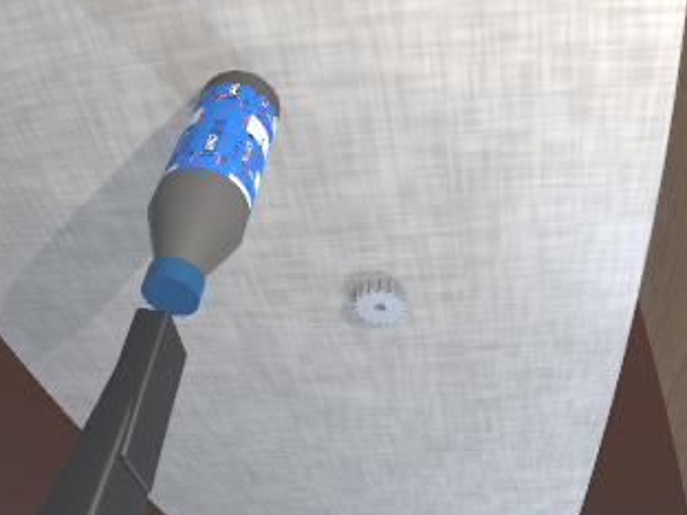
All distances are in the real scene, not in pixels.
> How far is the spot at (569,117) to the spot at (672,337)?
Approximately 42.7 inches.
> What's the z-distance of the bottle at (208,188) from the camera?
Approximately 13 inches.
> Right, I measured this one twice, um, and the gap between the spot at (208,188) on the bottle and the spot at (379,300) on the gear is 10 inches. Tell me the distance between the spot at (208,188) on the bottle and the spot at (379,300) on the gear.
10 inches.
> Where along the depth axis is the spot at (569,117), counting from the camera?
Approximately 17 inches.
